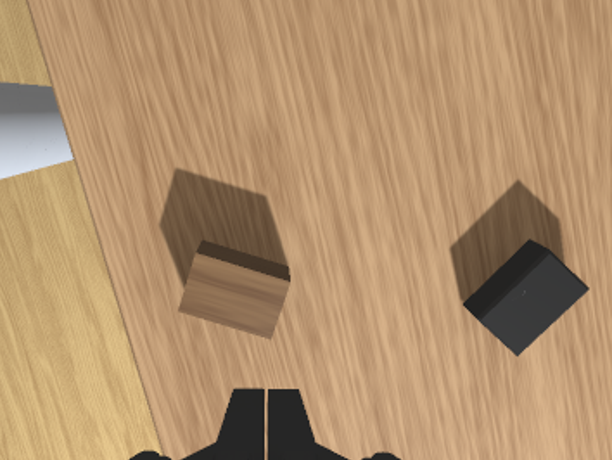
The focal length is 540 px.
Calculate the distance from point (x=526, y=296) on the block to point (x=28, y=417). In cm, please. The straight-line distance between point (x=526, y=296) on the block and point (x=28, y=417) is 109 cm.
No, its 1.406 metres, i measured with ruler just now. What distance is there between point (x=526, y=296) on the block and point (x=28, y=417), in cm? The straight-line distance between point (x=526, y=296) on the block and point (x=28, y=417) is 140.6 cm.
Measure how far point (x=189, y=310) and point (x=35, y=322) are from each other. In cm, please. A straight line from point (x=189, y=310) to point (x=35, y=322) would be 117.9 cm long.
